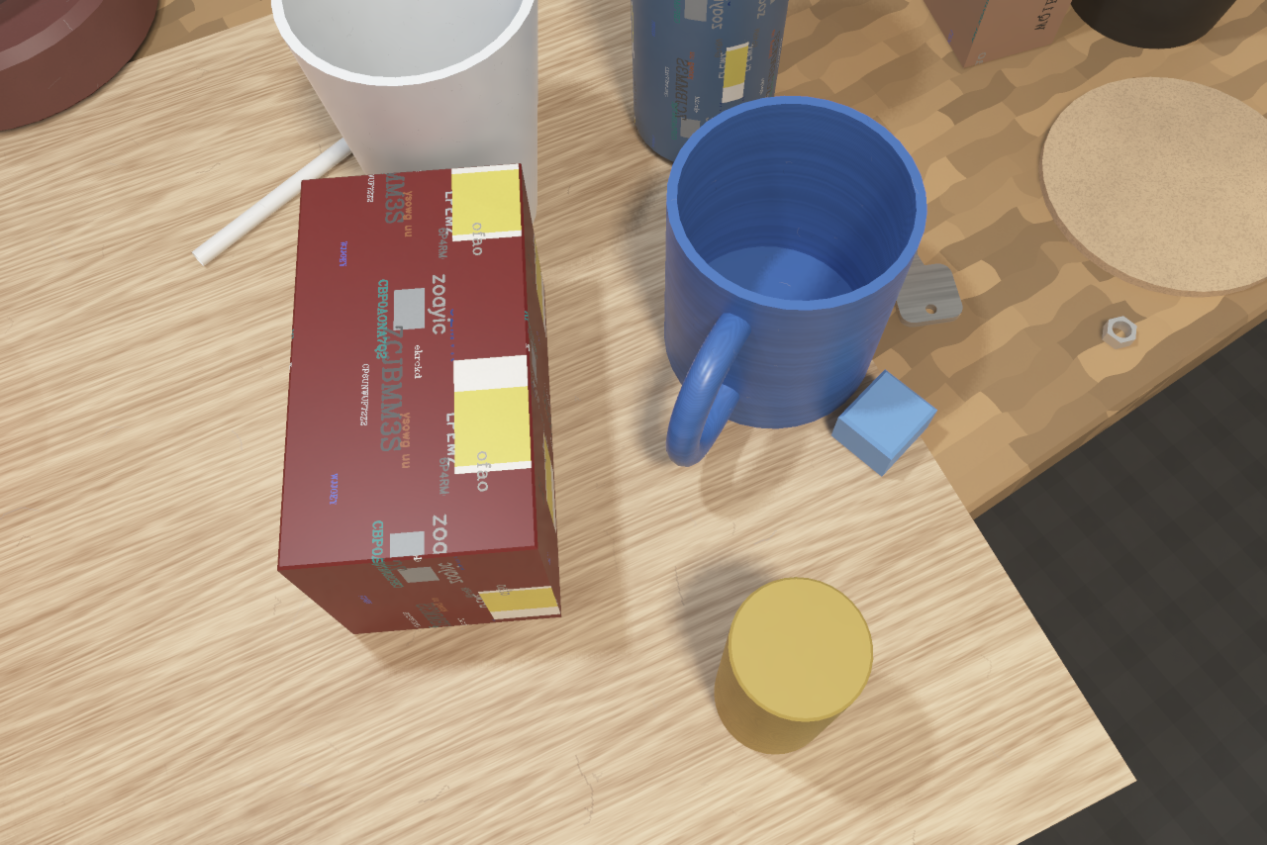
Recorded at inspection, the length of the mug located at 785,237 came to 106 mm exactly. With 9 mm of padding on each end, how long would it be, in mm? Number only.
124

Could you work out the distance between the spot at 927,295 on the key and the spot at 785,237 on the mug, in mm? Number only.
55

